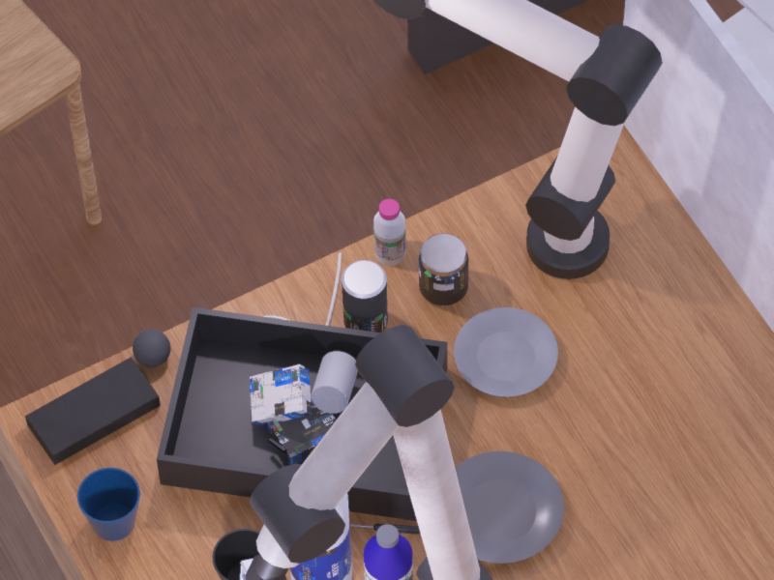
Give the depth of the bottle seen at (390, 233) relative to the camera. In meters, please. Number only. 4.74
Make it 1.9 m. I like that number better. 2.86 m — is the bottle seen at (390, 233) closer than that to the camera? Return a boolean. False
